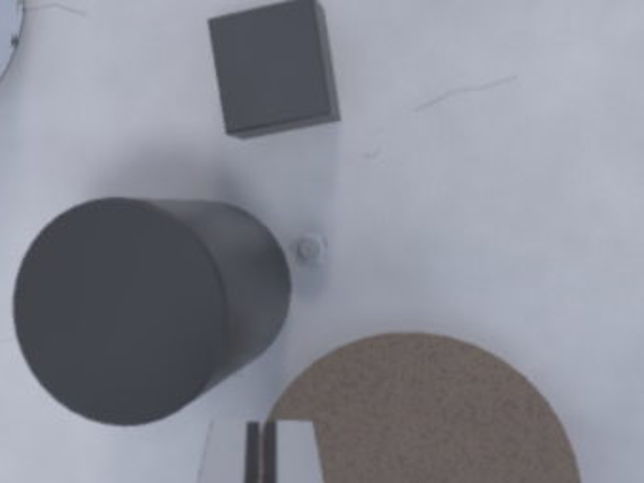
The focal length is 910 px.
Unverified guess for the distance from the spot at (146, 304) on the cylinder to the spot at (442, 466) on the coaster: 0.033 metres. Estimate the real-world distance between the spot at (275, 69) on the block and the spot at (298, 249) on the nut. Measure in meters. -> ~0.052 metres.
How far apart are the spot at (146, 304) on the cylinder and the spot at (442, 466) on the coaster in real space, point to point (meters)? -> ~0.106 metres.
